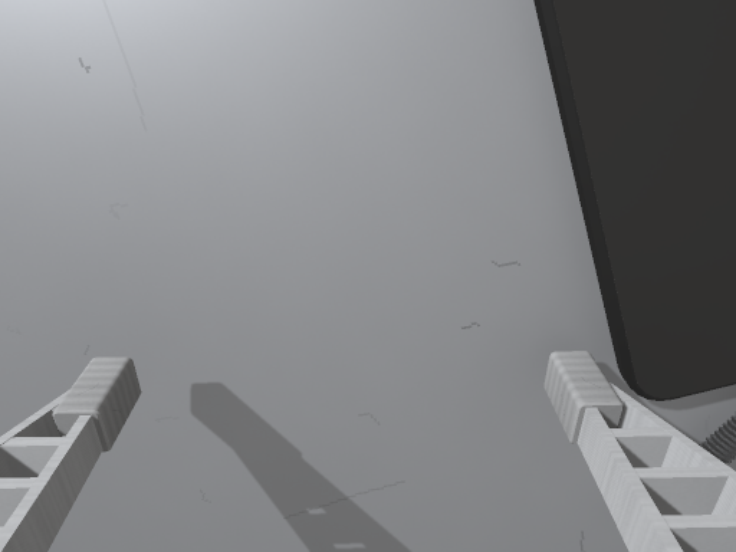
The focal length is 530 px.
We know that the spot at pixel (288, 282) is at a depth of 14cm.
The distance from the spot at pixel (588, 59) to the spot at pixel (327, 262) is 8cm.
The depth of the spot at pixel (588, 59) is 11cm.
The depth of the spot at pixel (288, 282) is 14cm.
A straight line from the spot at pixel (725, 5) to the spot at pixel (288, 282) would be 11cm long.
